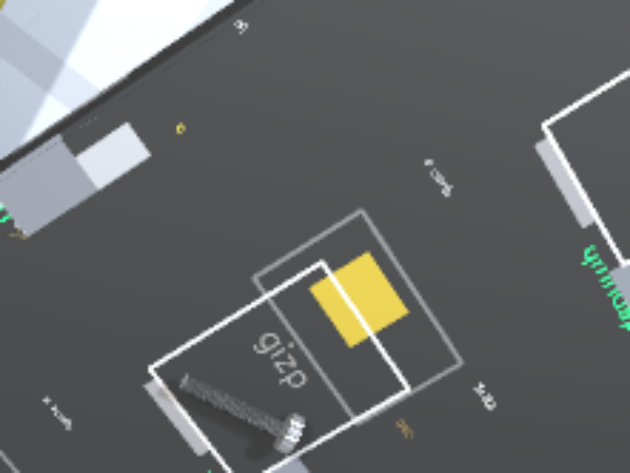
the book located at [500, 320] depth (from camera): 20.3 cm
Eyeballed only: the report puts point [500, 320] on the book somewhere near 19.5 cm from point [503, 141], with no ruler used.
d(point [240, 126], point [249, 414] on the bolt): 5 cm
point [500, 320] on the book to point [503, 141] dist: 3.2 cm
